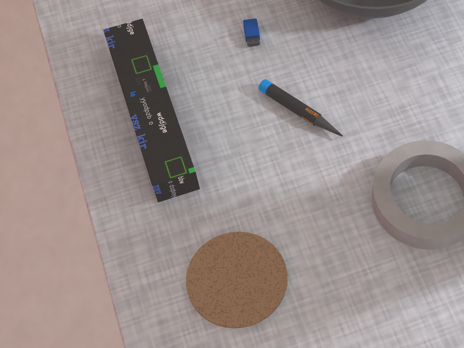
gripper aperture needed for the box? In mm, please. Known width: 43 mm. According to the information above, 43 mm.
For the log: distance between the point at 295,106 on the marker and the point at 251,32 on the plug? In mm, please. 111 mm
